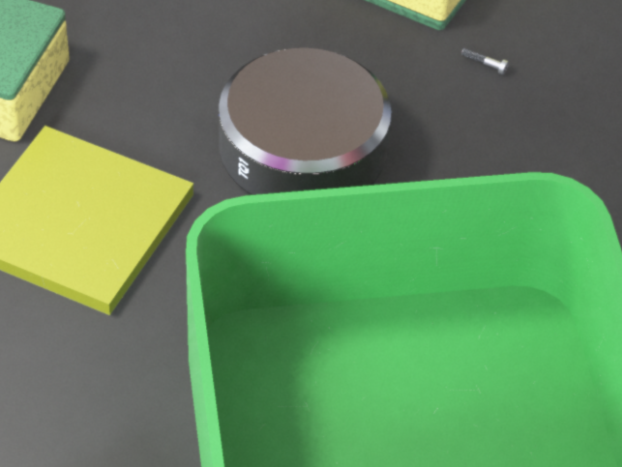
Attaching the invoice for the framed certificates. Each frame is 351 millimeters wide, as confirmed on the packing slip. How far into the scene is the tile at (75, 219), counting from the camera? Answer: The camera is 886 millimeters from the tile at (75, 219).
